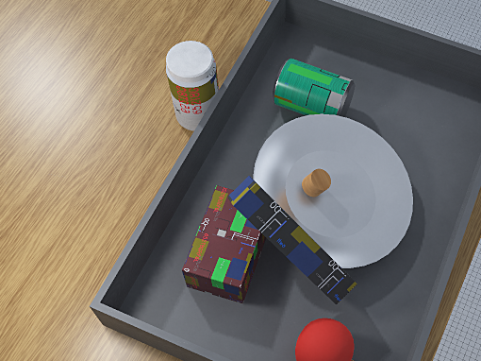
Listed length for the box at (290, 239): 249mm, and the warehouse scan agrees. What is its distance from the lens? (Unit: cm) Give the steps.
True size ≈ 24.9 cm (given)
Edge pixels: (237, 187), (345, 295)
Size in pixels = √((345 − 237)² + (295 − 187)²) = 153 px
Focal length ≈ 670 px
Distance = focal length × true size ÷ size in pixels = 670 × 24.9 ÷ 153 = 109.0 cm
